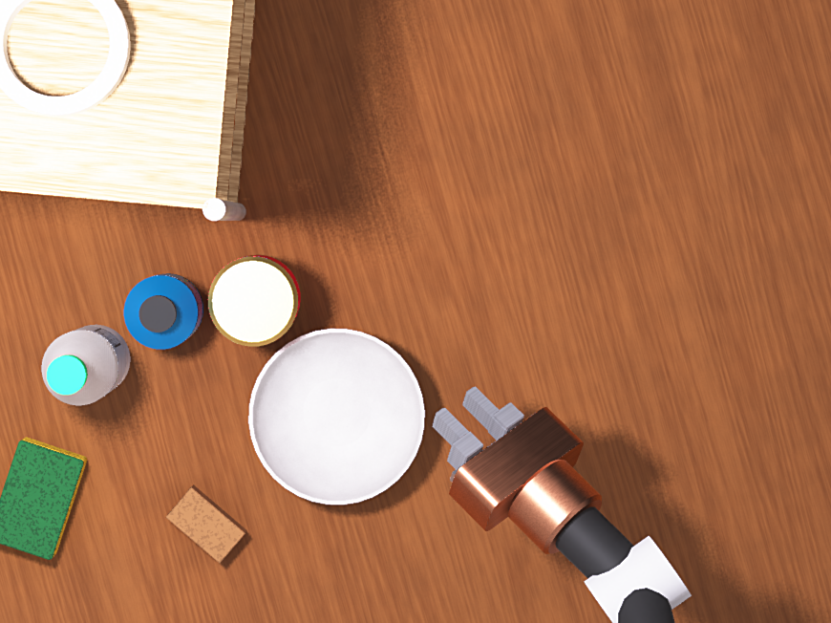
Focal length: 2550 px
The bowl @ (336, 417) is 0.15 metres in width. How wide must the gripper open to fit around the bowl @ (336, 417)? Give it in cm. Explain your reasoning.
Actual size = 15.0 cm (from the question)
Answer: 15.0 cm
